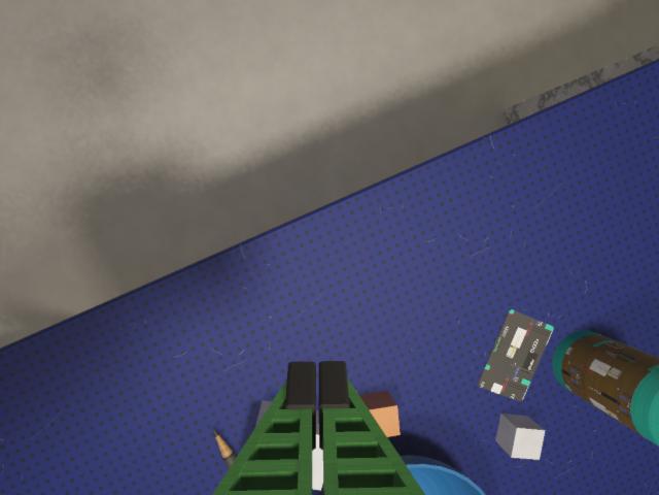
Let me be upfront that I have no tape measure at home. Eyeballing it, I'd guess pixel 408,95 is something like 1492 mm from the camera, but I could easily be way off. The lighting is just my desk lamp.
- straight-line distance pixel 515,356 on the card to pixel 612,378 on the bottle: 89 mm.
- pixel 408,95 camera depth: 1144 mm.
